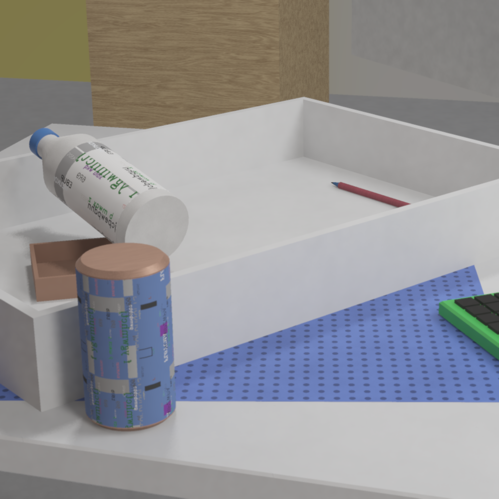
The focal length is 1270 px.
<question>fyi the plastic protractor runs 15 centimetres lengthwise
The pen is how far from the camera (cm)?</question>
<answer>139.4 centimetres.</answer>
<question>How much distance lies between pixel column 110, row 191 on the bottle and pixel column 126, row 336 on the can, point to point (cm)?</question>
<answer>30 centimetres.</answer>
